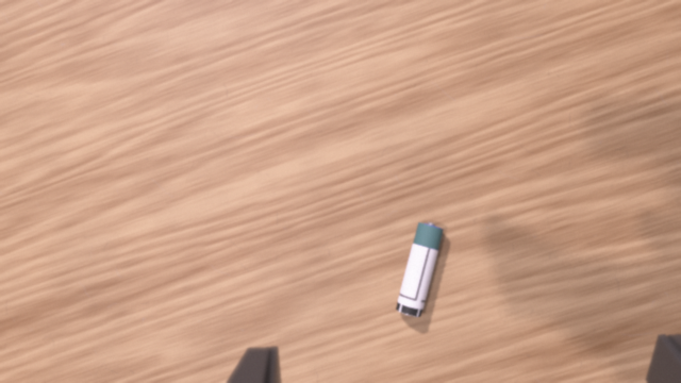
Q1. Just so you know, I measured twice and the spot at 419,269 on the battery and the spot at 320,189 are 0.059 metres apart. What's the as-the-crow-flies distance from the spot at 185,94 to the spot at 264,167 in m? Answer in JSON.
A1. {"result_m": 0.053}

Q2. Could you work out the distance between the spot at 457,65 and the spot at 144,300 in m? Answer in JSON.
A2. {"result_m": 0.185}

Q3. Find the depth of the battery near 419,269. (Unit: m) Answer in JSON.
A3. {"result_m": 0.253}

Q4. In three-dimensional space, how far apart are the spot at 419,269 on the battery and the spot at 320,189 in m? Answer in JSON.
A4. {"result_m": 0.059}

